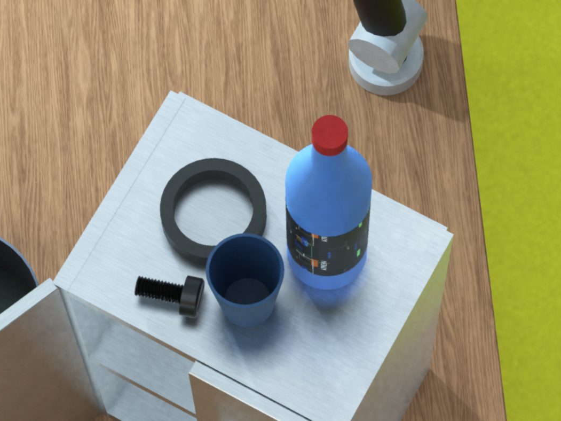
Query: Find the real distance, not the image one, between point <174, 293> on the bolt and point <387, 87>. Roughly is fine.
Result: approximately 0.7 m
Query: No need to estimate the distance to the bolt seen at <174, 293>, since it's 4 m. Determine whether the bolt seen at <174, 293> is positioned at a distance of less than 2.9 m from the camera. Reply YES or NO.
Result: NO
